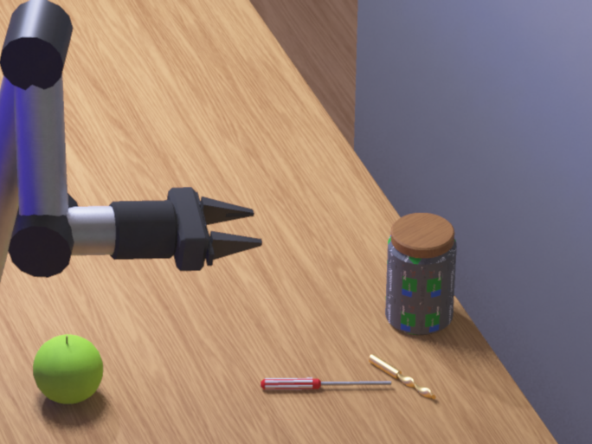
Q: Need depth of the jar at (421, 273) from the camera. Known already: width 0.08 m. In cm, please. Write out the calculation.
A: Actual span = 8.0 cm (from the question)
Edges: (387, 272), (454, 275)
Span in the image = √((454 − 387)² + (275 − 272)²) = 67 px
Focal length ≈ 3220 px
Distance = focal length × actual span ÷ span in the image = 3220 × 8.0 ÷ 67 = 384.5 cm
